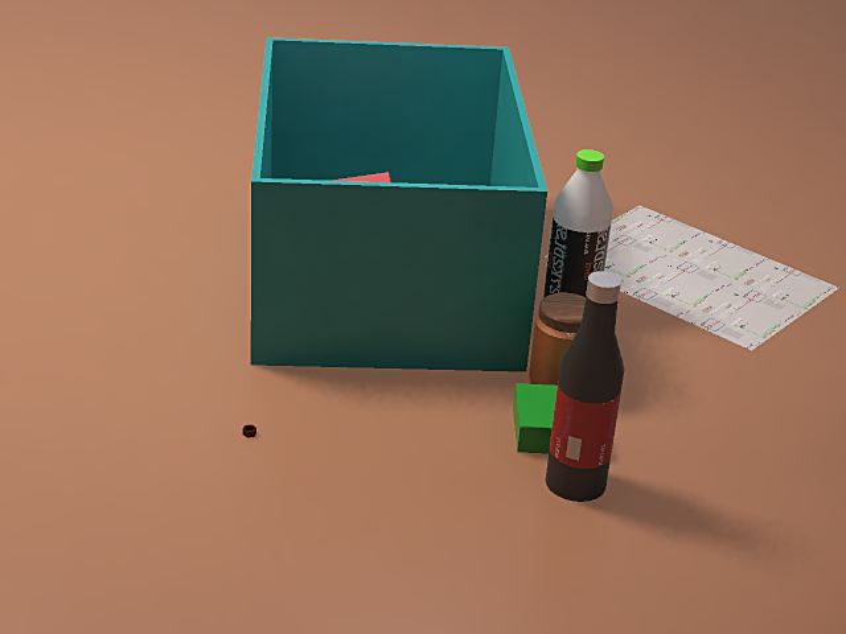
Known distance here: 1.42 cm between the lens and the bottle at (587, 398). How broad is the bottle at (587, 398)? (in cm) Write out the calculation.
1.42 cm can't be right, so I'll go by the picture.
Depth ~ 141.5 cm
Endpoints: (558, 381), (620, 390)
Size in pixels = sqrt((620 - 558)**2 + (390 - 381)**2) = 63 px
Focal length ~ 1520 px
Physical size = depth * size in pixels / focal length = 141.5 * 63 / 1520 = 5.9 cm
